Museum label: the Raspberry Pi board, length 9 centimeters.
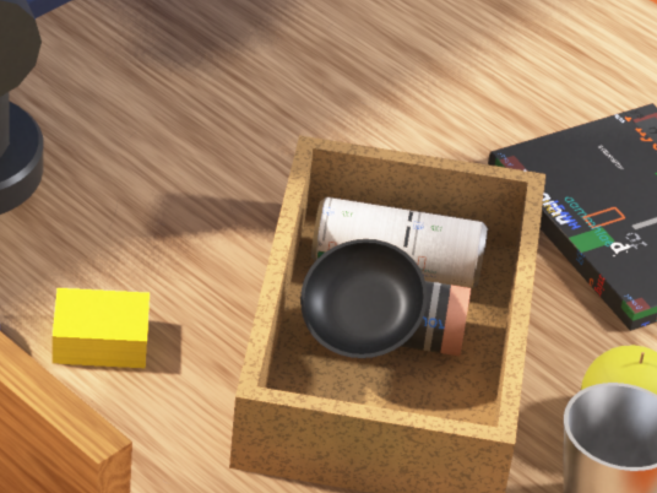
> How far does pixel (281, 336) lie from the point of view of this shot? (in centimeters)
183
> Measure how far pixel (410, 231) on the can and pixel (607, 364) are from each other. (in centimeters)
20
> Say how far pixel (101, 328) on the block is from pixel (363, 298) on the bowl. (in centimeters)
20
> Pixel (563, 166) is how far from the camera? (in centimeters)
199
